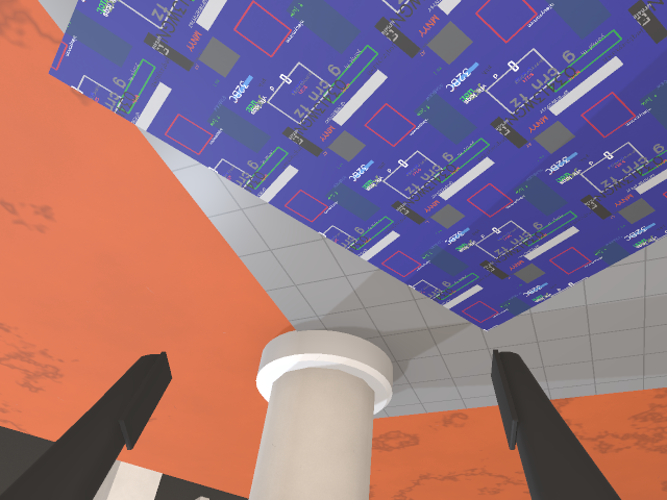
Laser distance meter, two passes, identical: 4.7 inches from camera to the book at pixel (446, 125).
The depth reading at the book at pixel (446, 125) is 4.7 inches.
